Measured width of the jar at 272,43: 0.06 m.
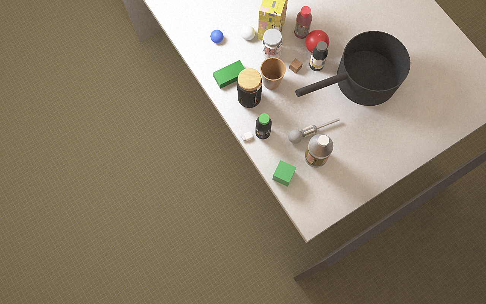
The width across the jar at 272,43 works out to 0.06 m.
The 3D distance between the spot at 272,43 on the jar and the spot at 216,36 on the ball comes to 0.2 m.
